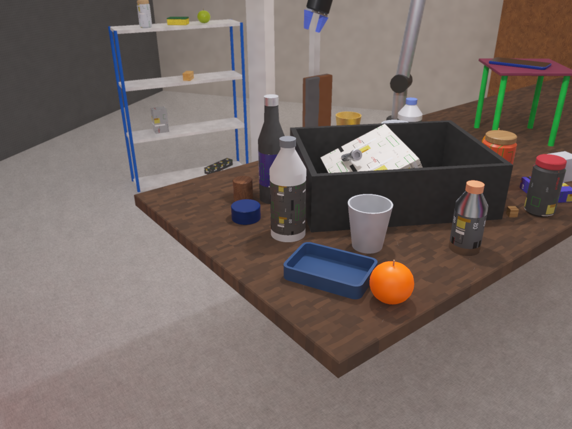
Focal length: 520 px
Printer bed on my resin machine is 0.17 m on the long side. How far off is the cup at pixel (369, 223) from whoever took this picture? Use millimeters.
921

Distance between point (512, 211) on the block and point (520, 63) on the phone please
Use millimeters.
568

